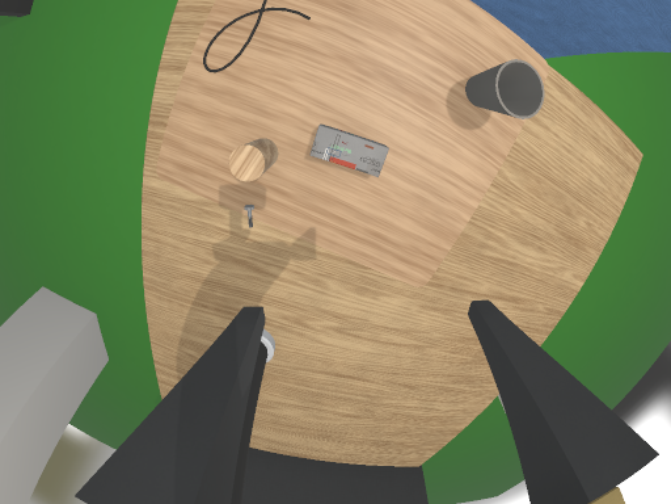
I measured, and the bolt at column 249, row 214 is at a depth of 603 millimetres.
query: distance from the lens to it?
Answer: Depth: 603 millimetres.
